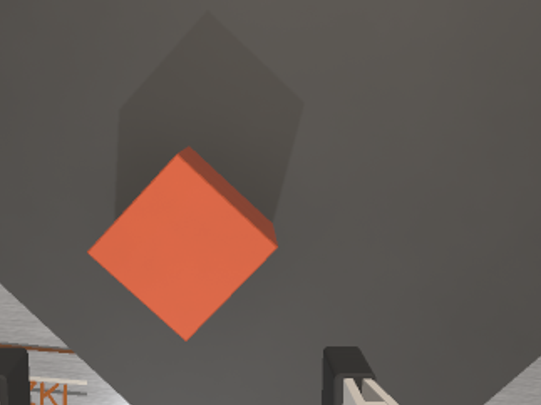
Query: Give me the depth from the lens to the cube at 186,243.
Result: Roughly 0.291 m from the viewpoint.
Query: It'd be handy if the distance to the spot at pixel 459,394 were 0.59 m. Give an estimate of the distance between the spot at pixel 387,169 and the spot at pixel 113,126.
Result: It comes to 0.151 m.
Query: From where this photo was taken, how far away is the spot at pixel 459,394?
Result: Roughly 0.373 m.
